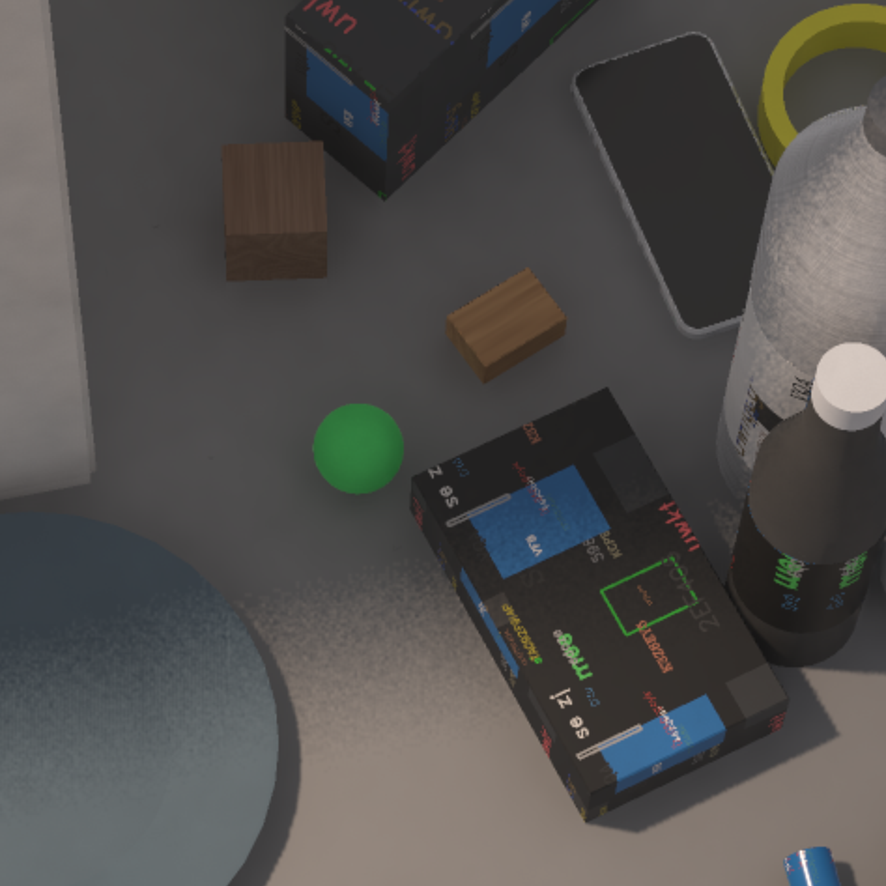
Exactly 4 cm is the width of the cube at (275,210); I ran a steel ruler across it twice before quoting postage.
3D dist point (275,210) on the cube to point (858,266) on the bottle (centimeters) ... 30
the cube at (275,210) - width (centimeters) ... 4
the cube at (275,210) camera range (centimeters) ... 171
